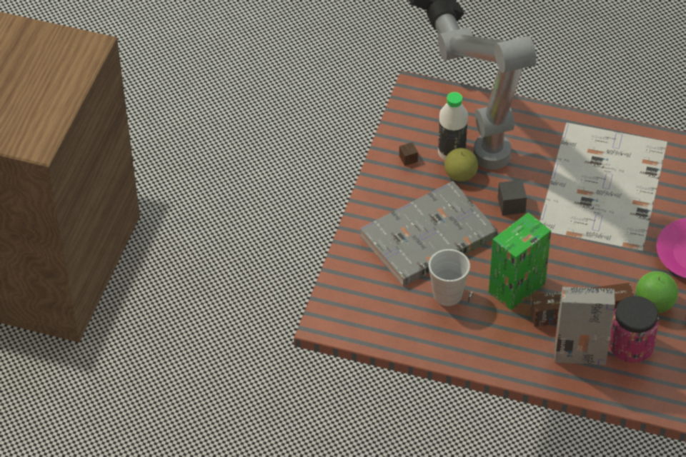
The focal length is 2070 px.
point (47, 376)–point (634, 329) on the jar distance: 1.69 m.
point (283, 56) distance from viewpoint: 5.62 m.
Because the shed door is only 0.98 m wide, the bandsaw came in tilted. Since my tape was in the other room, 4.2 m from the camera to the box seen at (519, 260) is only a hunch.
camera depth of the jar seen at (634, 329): 3.81 m.
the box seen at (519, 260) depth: 3.86 m.
